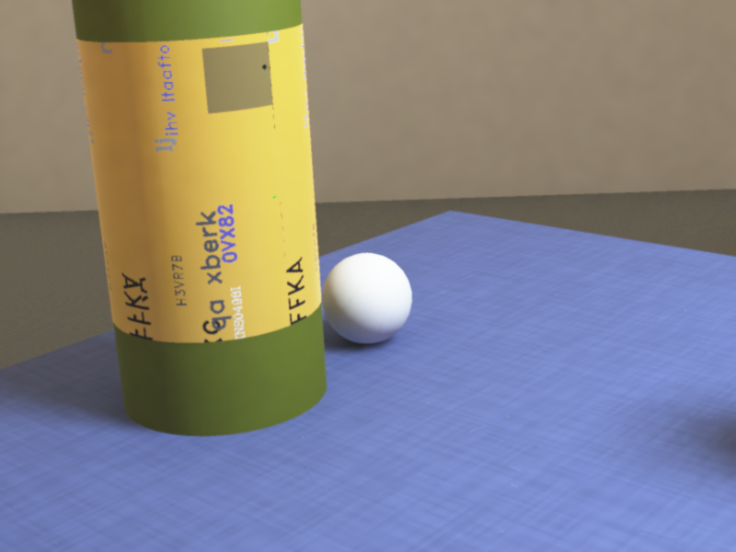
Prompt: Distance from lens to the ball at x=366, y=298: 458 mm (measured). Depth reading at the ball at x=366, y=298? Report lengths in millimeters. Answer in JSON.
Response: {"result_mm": 458}

